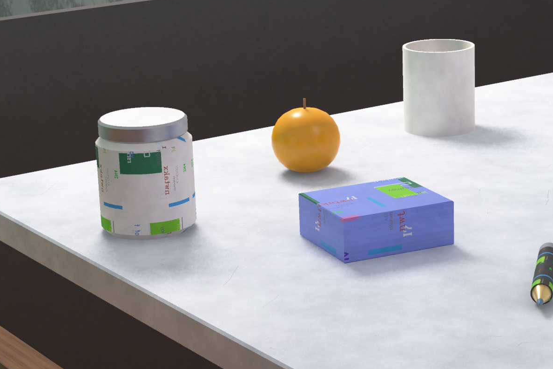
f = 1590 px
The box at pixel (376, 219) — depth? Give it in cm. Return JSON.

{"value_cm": 127.5}

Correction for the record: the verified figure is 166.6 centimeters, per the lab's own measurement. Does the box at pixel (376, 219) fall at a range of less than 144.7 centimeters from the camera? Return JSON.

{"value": false}

